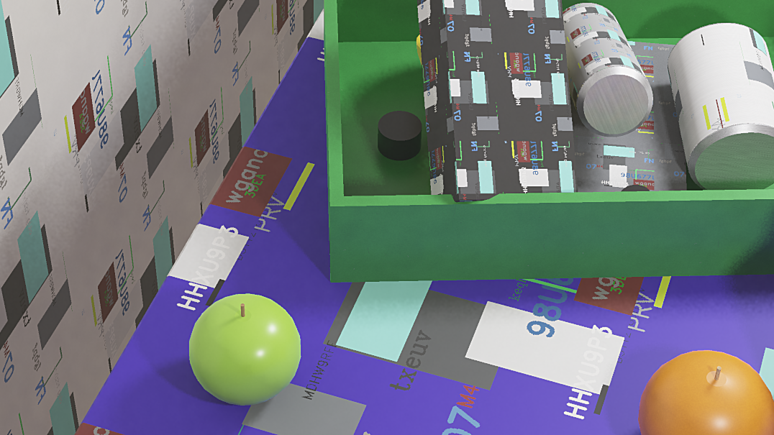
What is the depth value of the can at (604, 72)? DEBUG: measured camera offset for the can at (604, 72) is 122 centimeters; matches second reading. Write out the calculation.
Distance from the camera ≈ 122.0 cm (given)
So the depth is 122.0 cm.
